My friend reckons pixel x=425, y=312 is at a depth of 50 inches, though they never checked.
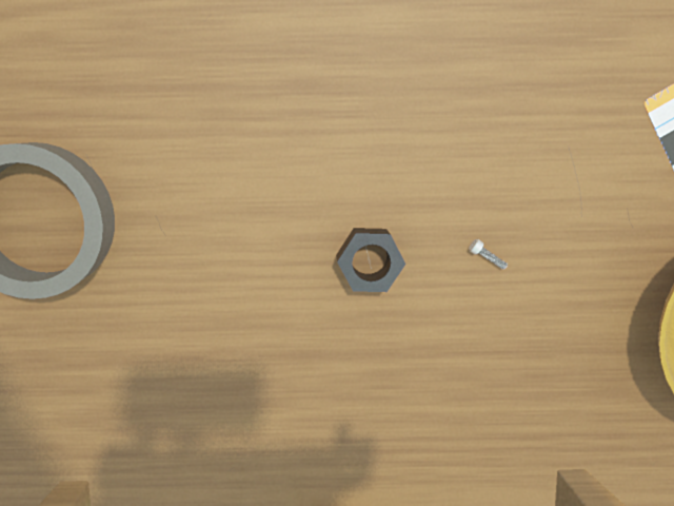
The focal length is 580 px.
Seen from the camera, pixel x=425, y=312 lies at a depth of 15.9 inches.
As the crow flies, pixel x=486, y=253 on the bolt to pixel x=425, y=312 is 2.3 inches.
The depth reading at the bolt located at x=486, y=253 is 15.3 inches.
